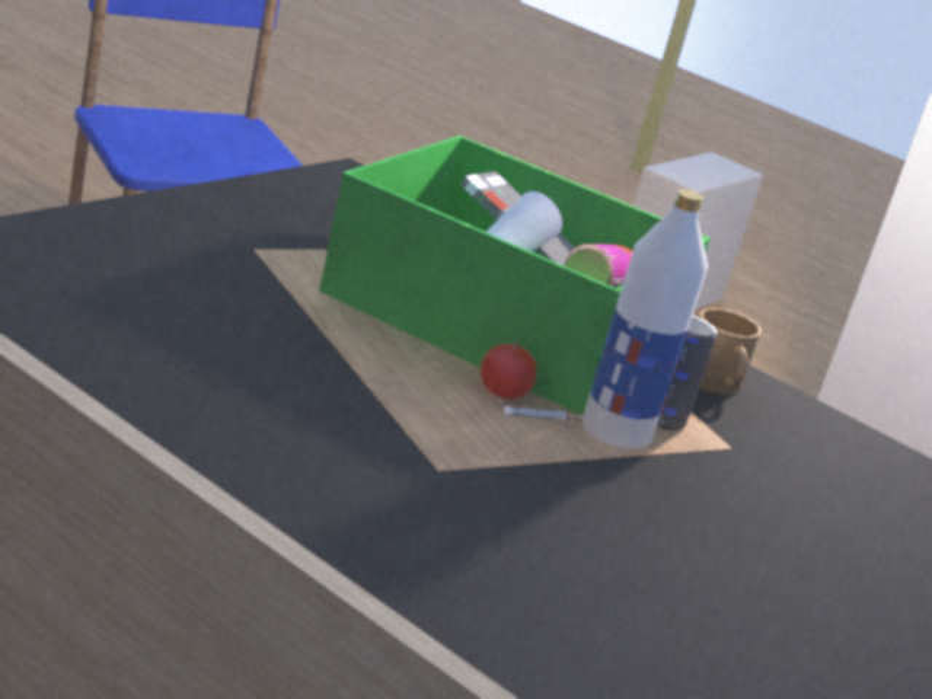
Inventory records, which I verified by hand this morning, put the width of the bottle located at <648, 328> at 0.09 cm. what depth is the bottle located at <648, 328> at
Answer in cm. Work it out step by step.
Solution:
0.09 cm can't be right, so I'll go by the picture.
Physical size ≈ 8.6 cm
Endpoints: (616, 306), (687, 329)
Size in pixels = sqrt((687 - 616)^2 + (329 - 306)^2) = 75 px
Focal length ≈ 1540 px
Distance = focal length * physical size / size in pixels = 1540 * 8.6 / 75 = 176.6 cm
